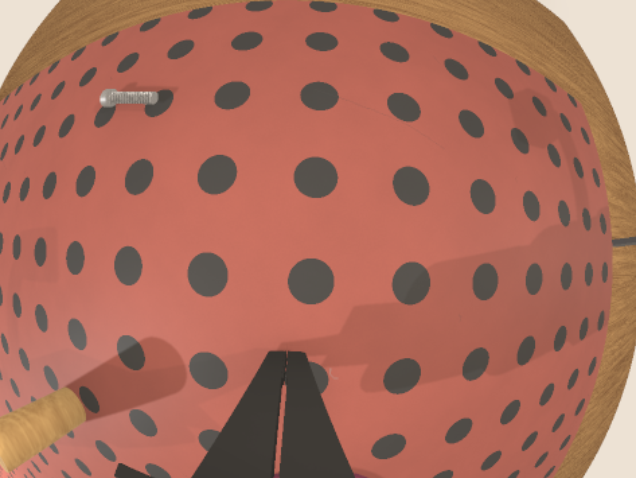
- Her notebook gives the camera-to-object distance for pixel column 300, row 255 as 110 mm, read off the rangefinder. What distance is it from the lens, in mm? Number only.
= 110
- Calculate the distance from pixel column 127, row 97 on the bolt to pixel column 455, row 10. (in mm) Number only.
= 2453
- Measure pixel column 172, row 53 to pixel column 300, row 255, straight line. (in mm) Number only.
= 160
